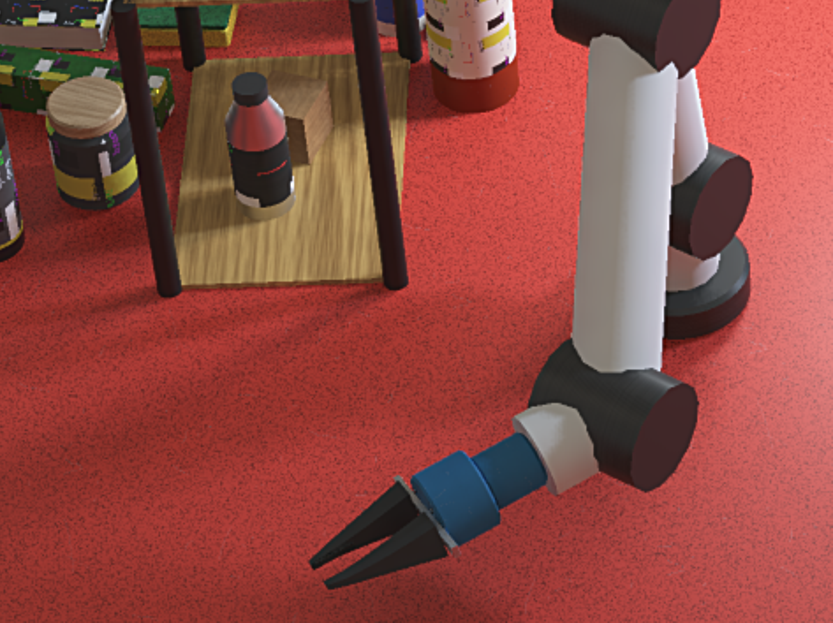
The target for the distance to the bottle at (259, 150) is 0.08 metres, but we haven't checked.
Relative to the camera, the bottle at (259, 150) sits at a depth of 4.26 metres.
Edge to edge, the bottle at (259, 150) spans 0.05 metres.
